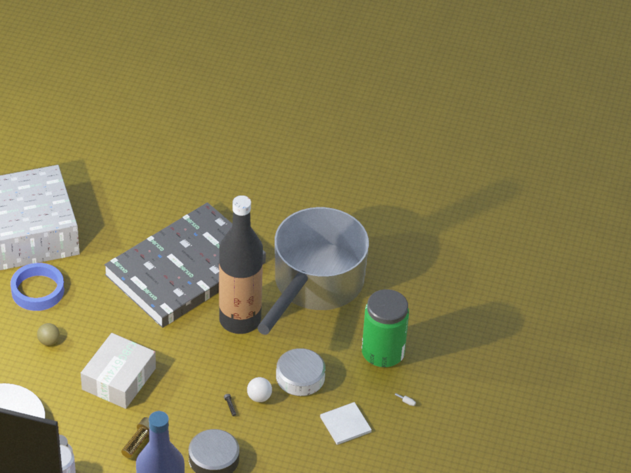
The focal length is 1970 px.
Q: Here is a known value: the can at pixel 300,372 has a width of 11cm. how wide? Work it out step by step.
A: Actual span ≈ 11.0 cm (from the question)
There's nothing to calculate: the width is 11.0 cm.
